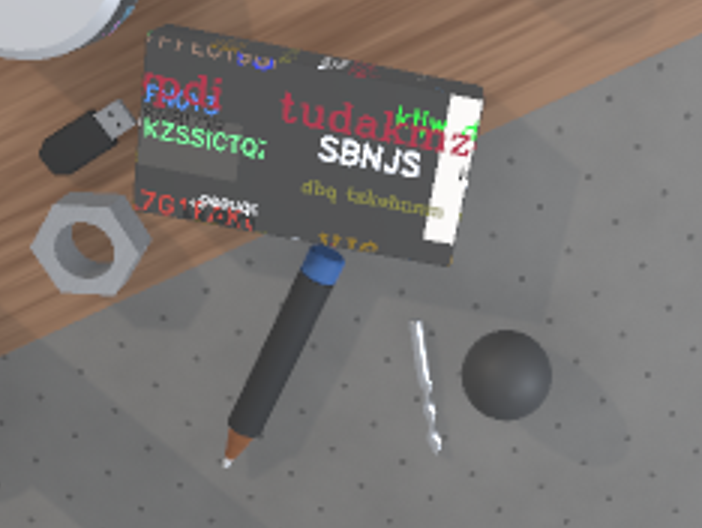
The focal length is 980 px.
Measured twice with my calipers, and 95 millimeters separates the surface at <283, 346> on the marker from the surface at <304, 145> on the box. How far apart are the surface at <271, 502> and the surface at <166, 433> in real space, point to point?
Approx. 60 millimeters
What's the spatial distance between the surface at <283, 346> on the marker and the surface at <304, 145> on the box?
95 millimeters
